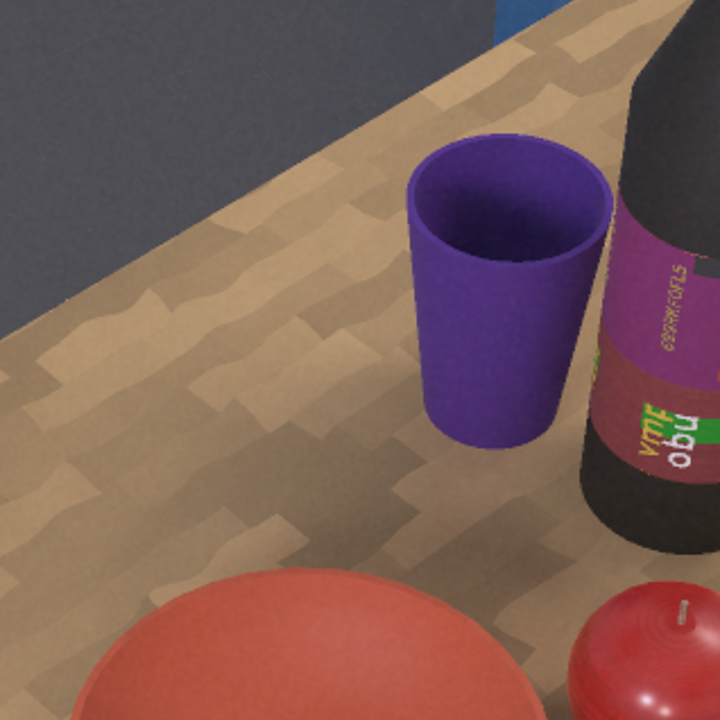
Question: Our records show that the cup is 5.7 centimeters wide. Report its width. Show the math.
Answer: Physical span ≈ 5.7 cm (as stated)
There's nothing to calculate: the width is 5.7 cm.
